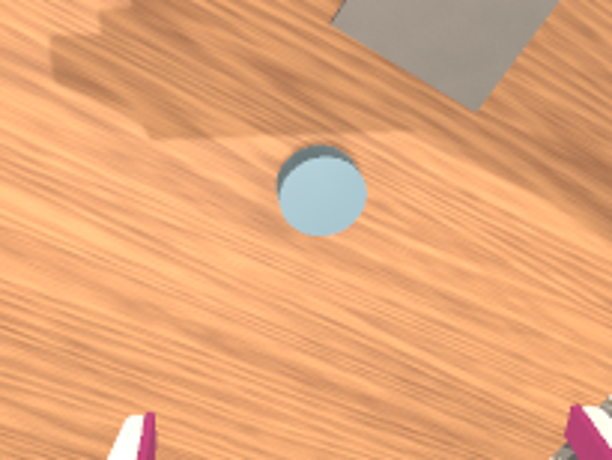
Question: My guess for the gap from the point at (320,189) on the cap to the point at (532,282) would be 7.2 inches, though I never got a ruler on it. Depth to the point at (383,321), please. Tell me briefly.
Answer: 10 inches from the camera.

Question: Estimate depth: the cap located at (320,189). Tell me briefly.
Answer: 8.1 inches or so.

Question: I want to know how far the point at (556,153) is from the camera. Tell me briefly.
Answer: Approximately 8.9 inches.

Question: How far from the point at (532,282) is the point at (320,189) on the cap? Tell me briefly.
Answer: Looks like 4.1 inches.

